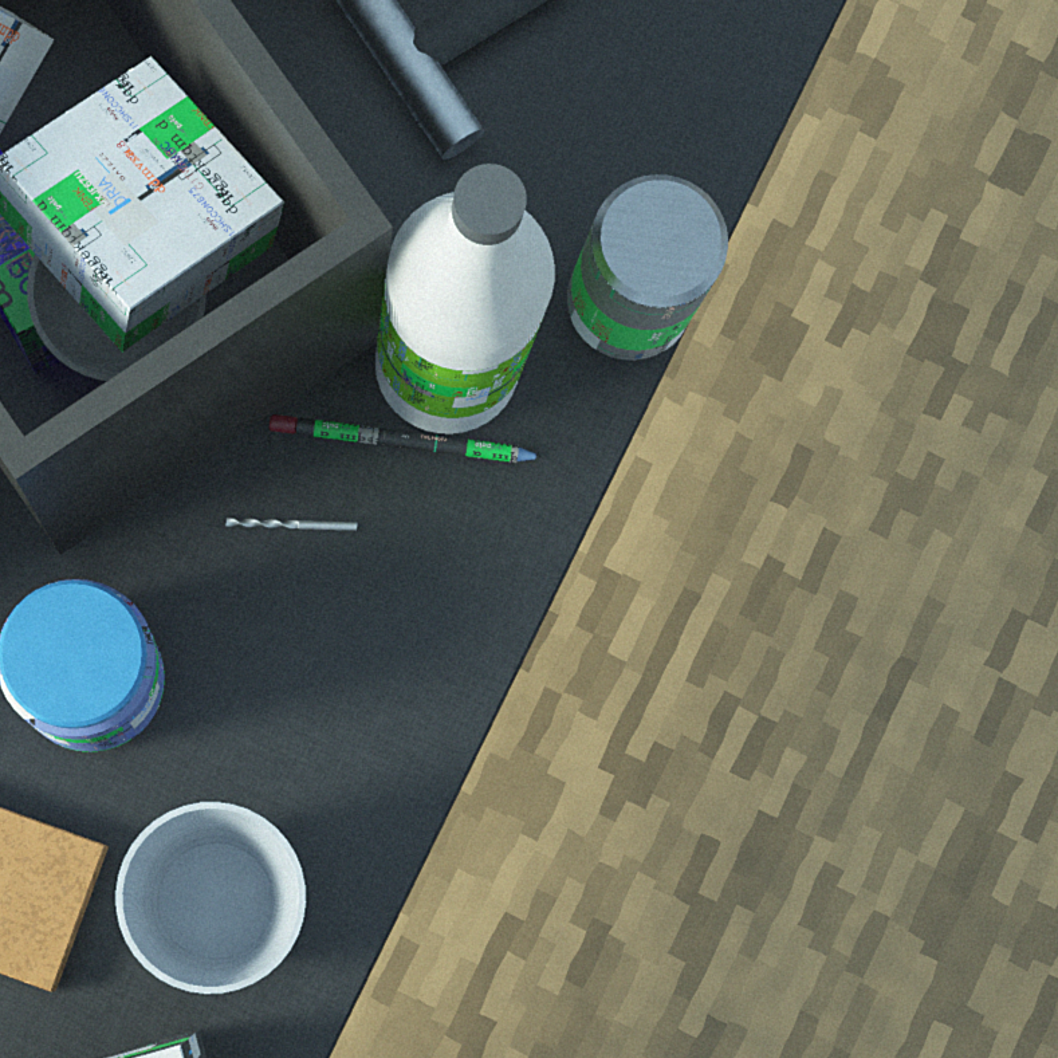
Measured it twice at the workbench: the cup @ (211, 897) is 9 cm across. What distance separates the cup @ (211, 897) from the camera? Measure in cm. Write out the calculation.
Actual span = 9.0 cm (from the question)
Edges: (117, 897), (305, 897)
Span in pixels = 305 - 117 = 188 px
Focal length ≈ 2600 px
Depth = focal length · actual span / span in pixels = 2600 · 9.0 / 188 = 124.5 cm
